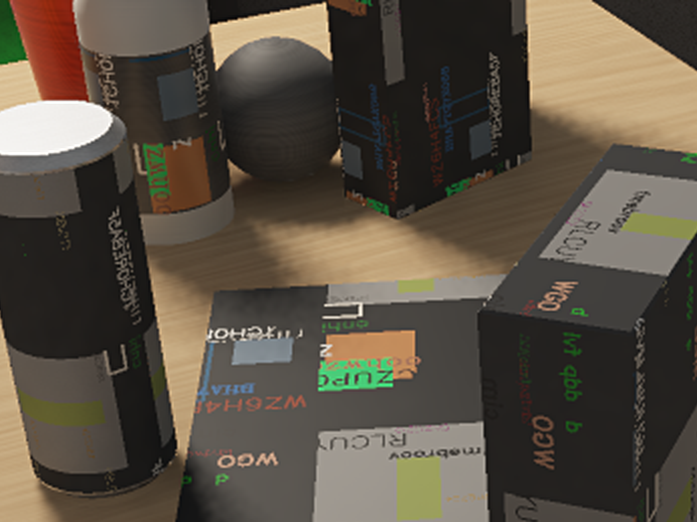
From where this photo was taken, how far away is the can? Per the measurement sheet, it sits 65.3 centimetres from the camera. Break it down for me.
Distance from the camera: about 65.3 cm (from the question)
There's nothing to calculate: the depth is 65.3 cm.
